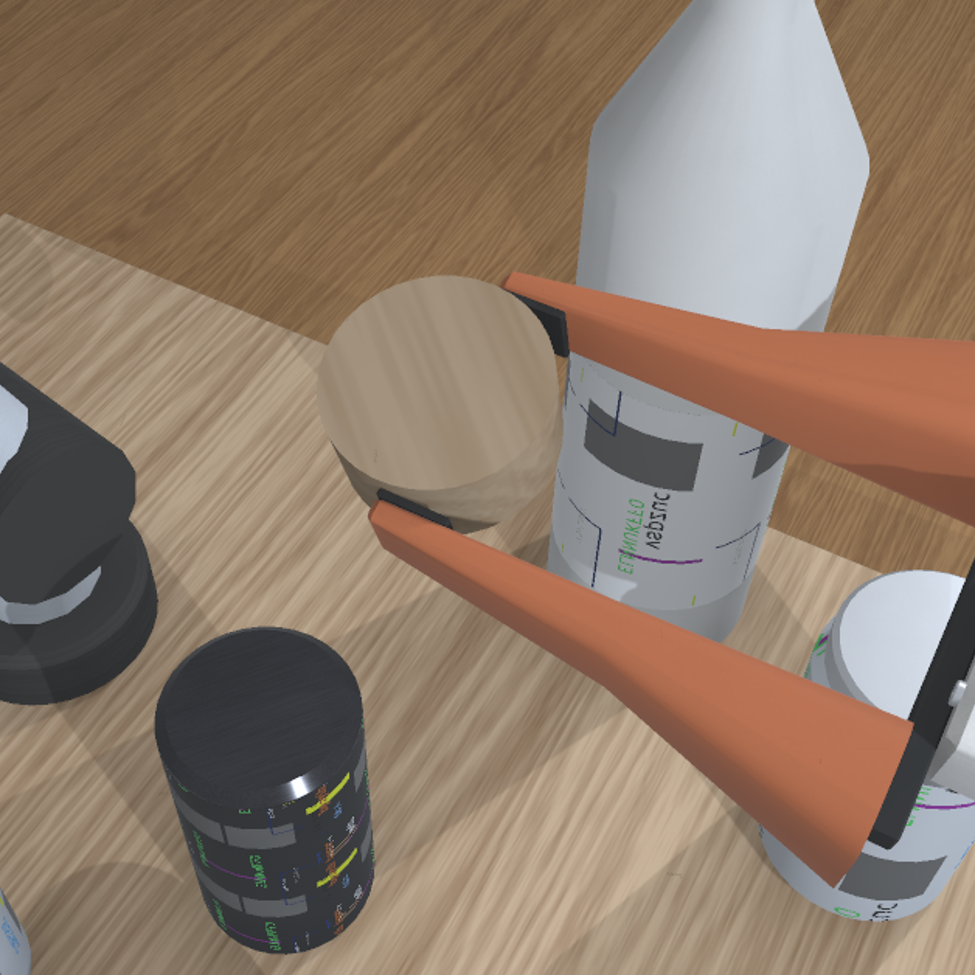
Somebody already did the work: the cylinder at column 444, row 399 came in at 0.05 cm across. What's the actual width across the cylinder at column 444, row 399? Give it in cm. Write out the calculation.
0.05 cm can't be right, so I'll go by the picture.
Depth ≈ 28.6 cm
Opposite edges: (337, 455), (553, 354)
Size in pixels = √((553 − 337)² + (455 − 354)²) = 238 px
Focal length ≈ 1380 px
Actual size = depth × size in pixels / focal length = 28.6 × 238 / 1380 = 4.9 cm
